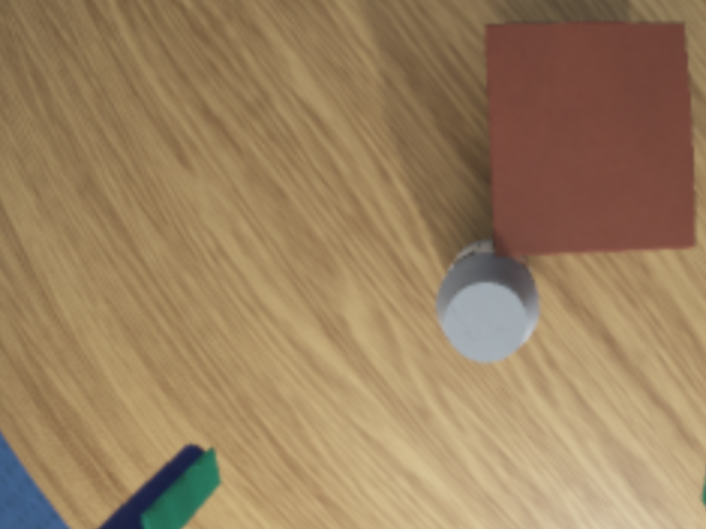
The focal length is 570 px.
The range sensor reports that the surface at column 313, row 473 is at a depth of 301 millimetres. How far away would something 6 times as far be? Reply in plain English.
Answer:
That would be 1806 millimetres.
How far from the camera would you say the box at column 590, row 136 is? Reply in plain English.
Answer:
The z-distance from the camera to the box at column 590, row 136 is 176 millimetres.
